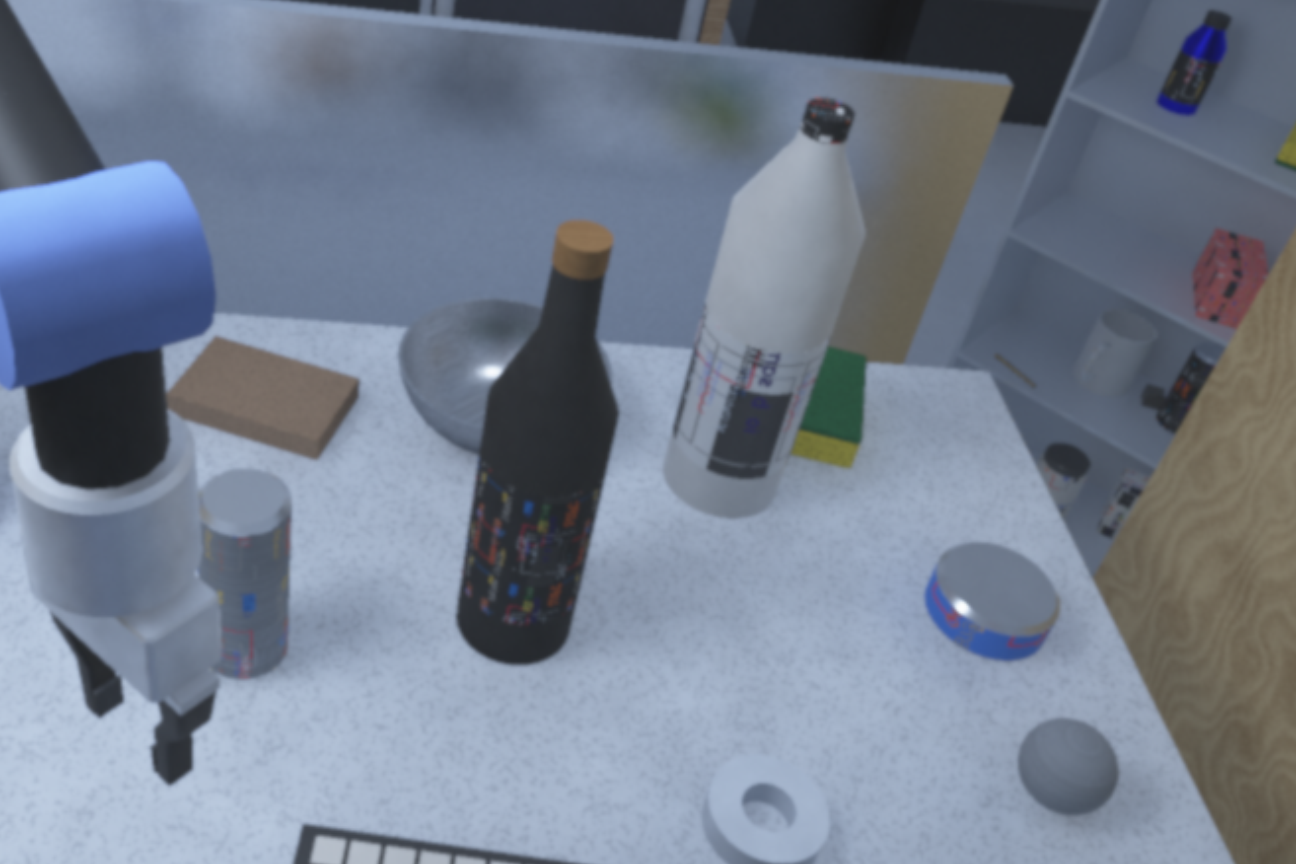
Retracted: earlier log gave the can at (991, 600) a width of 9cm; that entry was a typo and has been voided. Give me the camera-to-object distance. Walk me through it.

Actual size ≈ 8.2 cm
Endpoints: (934, 572), (1050, 630)
Size in pixels = √((1050 − 934)² + (630 − 572)²) = 130 px
Focal length ≈ 1330 px
Distance from the camera = focal length × actual size / size in pixels = 1330 × 8.2 / 130 = 83.9 cm
